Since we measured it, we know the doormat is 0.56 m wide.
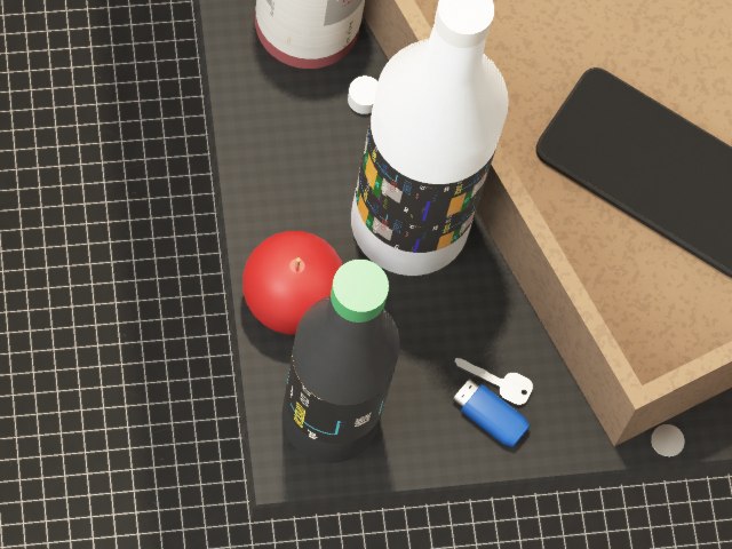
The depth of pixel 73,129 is 2.56 m.
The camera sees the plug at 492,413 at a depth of 1.65 m.
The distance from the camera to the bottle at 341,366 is 1.49 m.
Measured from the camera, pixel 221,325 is 2.5 m away.
